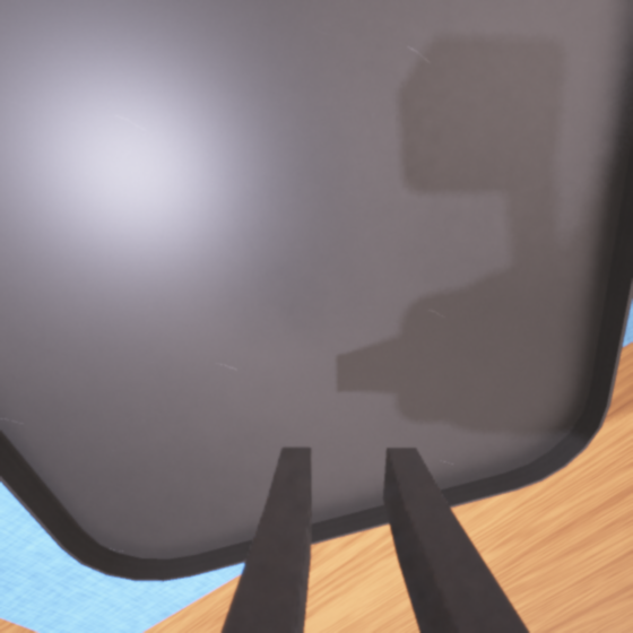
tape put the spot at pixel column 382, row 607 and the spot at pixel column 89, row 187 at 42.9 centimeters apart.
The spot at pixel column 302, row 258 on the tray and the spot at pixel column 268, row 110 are 6.8 centimeters apart.
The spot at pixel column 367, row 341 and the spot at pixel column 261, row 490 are 13.6 centimeters apart.
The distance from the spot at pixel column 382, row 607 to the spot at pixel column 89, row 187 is 42.9 centimeters.
